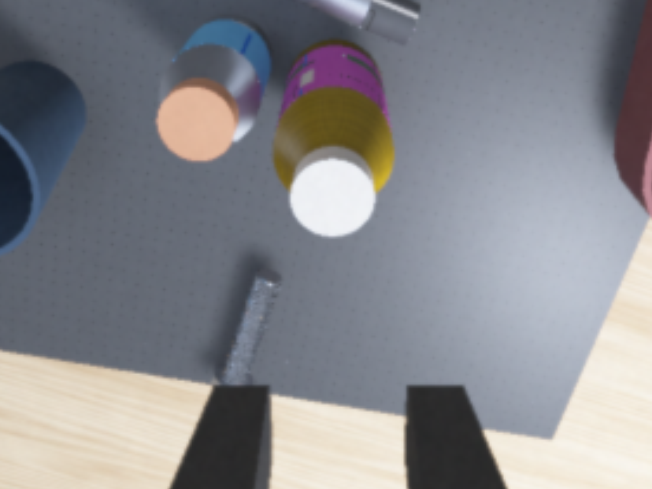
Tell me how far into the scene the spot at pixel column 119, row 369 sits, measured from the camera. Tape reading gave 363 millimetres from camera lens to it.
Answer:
363 millimetres, as you mentioned.
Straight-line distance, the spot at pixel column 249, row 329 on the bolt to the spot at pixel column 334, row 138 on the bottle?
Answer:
I get 143 millimetres.
